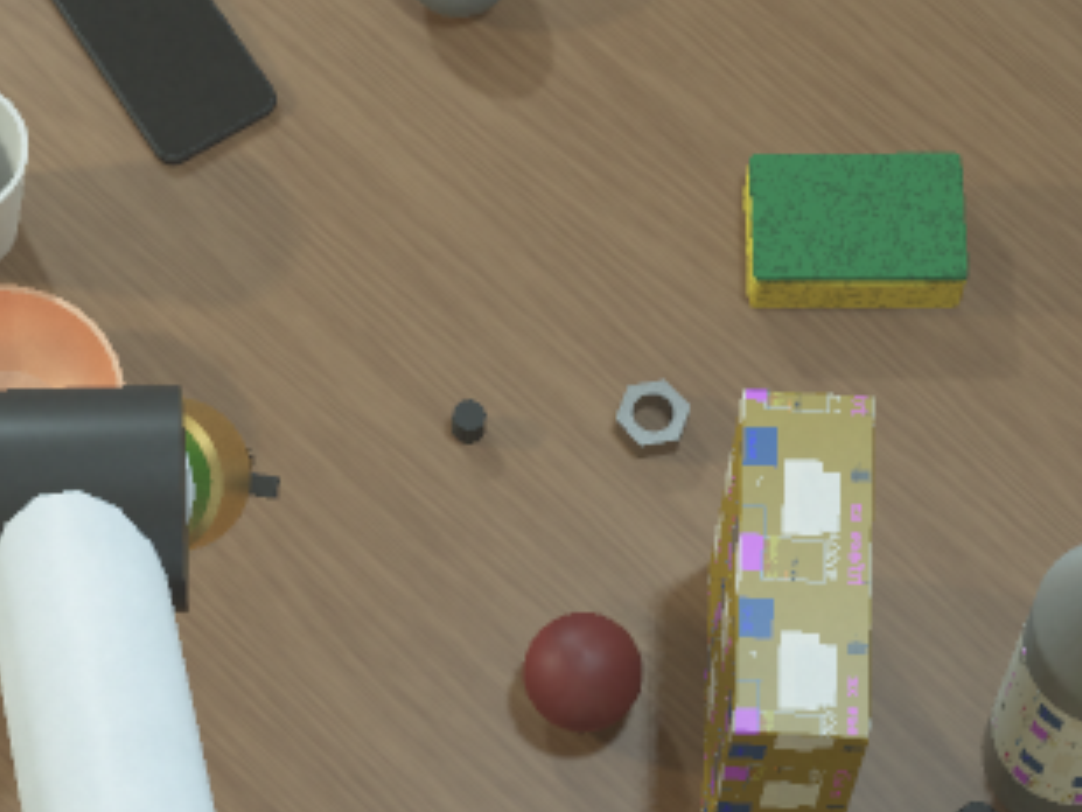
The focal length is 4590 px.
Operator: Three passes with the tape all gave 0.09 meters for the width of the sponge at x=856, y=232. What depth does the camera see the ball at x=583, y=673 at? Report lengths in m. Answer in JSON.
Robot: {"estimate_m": 2.58}
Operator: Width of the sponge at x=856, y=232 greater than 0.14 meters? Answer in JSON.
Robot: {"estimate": false}
